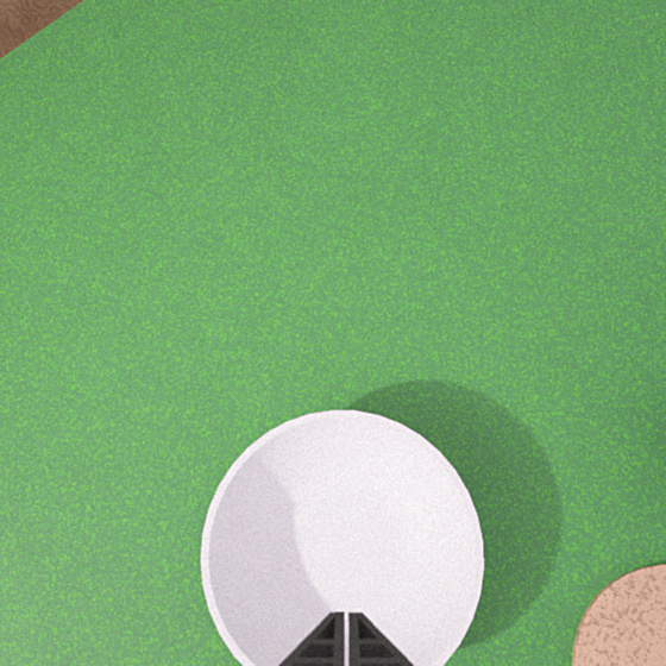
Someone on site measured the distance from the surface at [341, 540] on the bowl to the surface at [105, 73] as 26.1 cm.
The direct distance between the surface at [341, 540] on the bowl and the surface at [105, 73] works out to 26.1 cm.
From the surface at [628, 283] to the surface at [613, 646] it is 14.7 cm.
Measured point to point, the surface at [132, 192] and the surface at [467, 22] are 19 cm apart.
